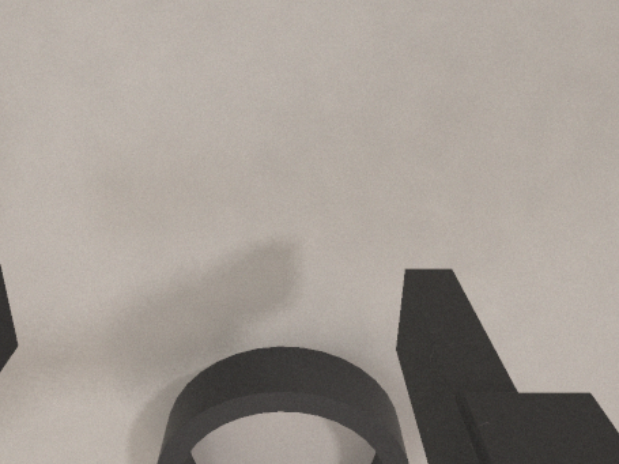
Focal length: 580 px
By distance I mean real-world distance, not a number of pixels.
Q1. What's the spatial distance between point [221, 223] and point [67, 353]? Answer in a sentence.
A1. The straight-line distance between point [221, 223] and point [67, 353] is 3.1 inches.

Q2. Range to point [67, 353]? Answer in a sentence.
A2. Seen from the camera, point [67, 353] lies at a depth of 8.3 inches.

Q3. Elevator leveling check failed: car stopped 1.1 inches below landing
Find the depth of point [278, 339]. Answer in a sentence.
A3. Point [278, 339] sits 8.3 inches from the camera.

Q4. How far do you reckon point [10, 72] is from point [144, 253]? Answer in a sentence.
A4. The distance from point [10, 72] to point [144, 253] is 2.7 inches.

